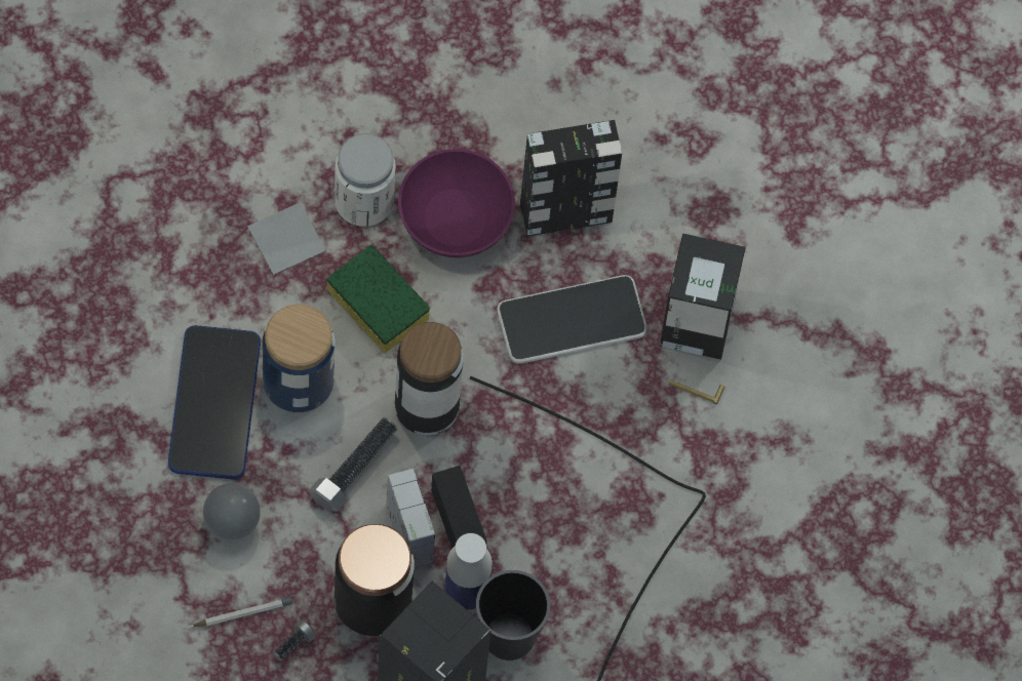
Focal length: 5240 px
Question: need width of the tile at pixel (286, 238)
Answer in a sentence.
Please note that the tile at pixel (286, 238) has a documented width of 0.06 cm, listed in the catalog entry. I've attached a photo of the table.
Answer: That 0.06 cm doesn't fit this picture. I'd estimate 0.06 m.

